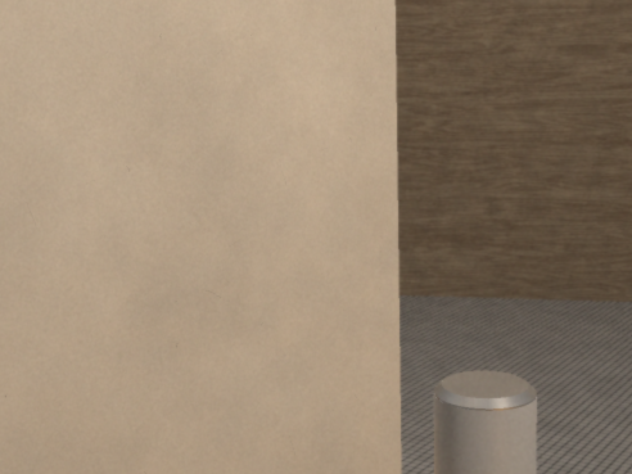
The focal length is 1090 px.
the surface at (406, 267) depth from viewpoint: 151.3 inches
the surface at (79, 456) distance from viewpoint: 12.1 inches
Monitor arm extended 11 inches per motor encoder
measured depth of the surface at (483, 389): 22.2 inches
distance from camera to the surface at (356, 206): 14.9 inches
